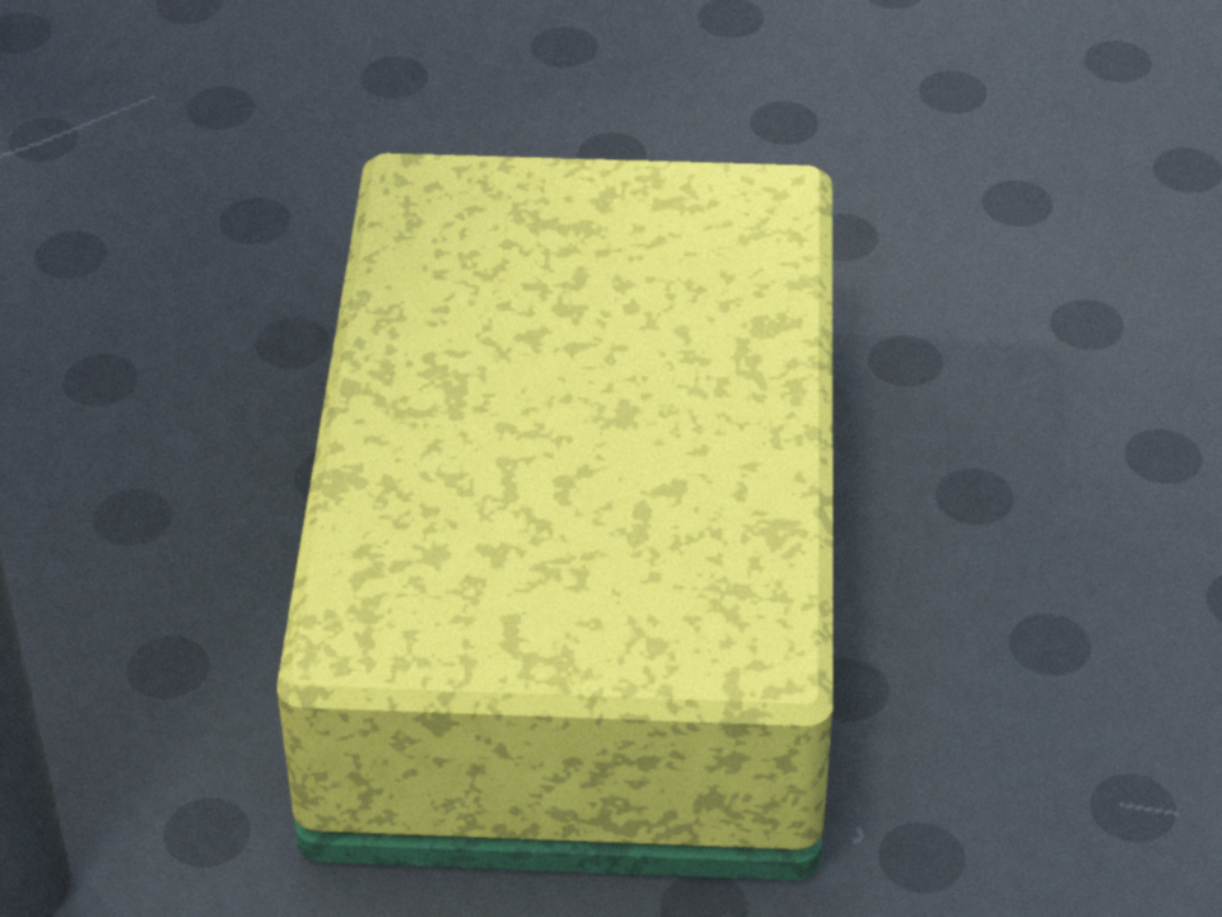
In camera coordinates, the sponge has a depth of 40.8 centimeters.
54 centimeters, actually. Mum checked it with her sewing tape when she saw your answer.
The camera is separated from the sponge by 54 centimeters.
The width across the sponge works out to 9.4 centimeters.
